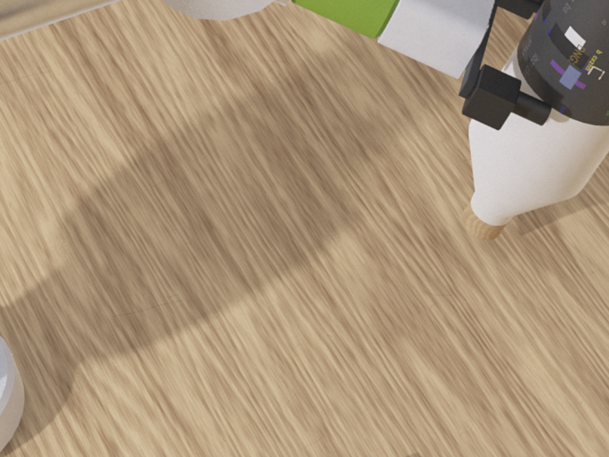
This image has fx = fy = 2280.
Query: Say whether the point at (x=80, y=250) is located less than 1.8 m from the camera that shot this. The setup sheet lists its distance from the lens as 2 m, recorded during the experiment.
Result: no
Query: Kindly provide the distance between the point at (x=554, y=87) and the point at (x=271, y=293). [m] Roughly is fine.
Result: 0.3 m
